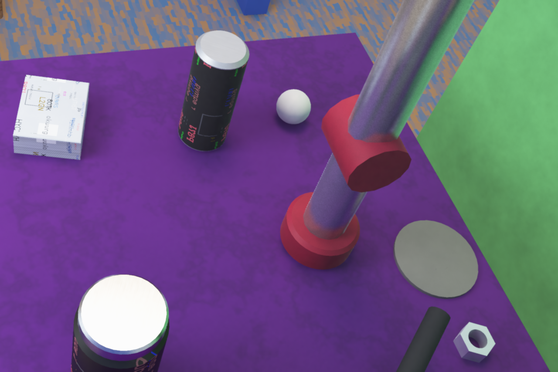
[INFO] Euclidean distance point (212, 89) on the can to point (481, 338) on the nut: 364 millimeters
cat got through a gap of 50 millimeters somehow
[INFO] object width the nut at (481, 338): 33 millimeters
